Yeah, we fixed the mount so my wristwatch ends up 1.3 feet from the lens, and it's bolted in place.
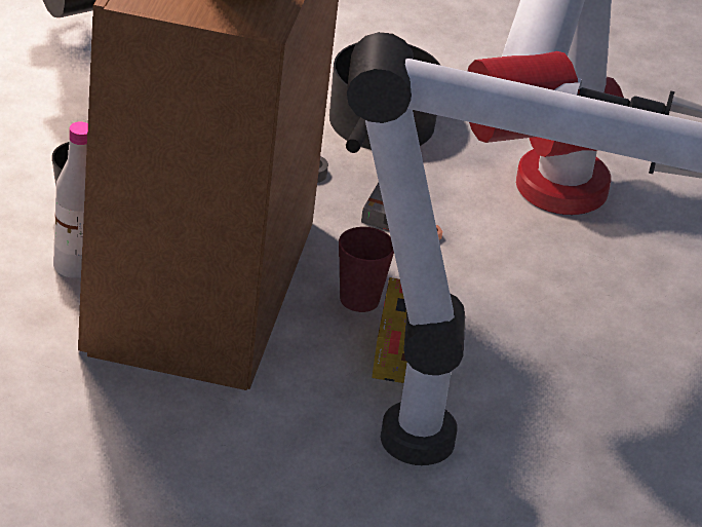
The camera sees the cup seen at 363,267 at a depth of 10.8 feet.
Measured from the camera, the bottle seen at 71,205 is 10.8 feet away.
